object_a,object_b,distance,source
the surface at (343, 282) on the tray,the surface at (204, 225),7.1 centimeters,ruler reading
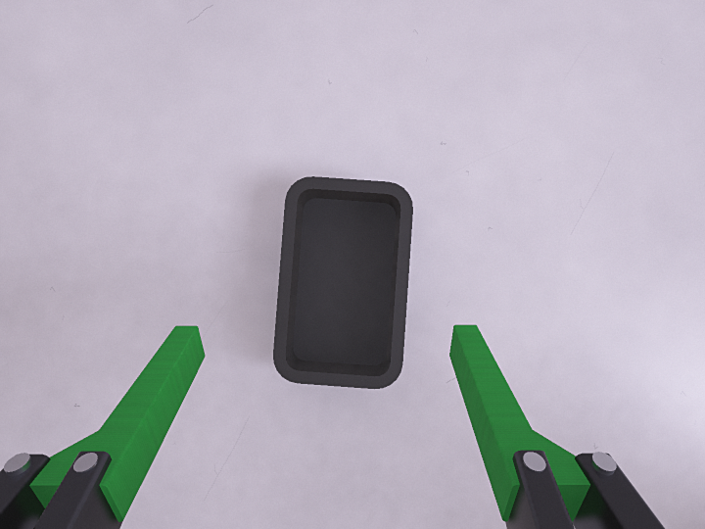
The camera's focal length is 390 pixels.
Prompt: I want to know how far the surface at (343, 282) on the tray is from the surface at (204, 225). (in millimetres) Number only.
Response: 71

